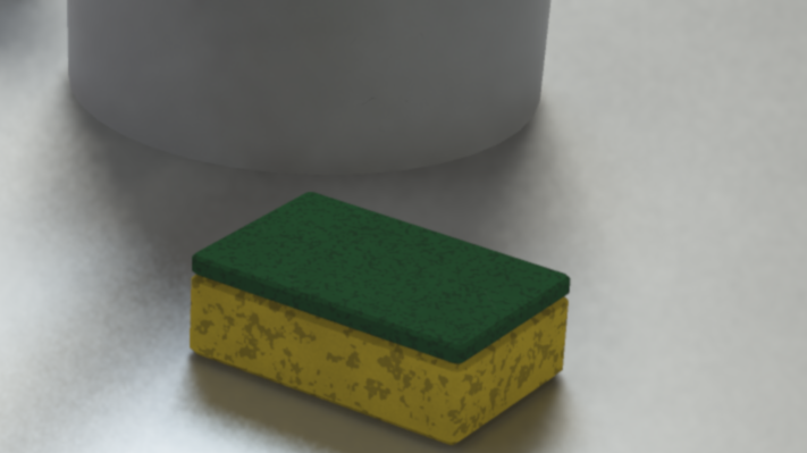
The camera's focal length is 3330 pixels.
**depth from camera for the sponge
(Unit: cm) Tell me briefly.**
Estimated at 92.5 cm.

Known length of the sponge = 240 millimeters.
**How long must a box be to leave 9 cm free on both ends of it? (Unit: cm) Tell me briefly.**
It works out to 42 cm.

